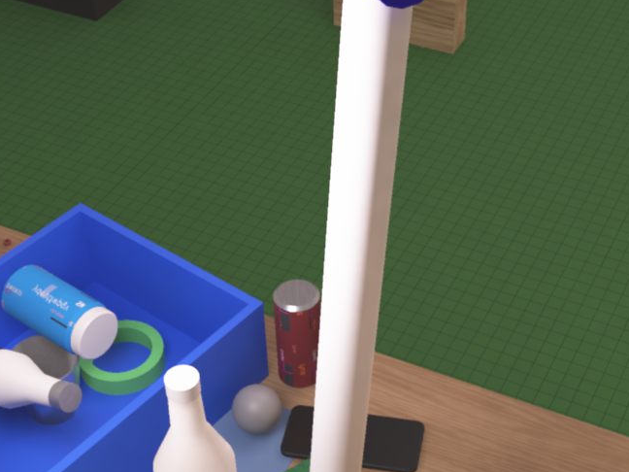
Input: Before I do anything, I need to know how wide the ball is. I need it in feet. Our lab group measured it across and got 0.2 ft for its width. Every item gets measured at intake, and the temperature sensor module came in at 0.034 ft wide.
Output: 0.2 ft
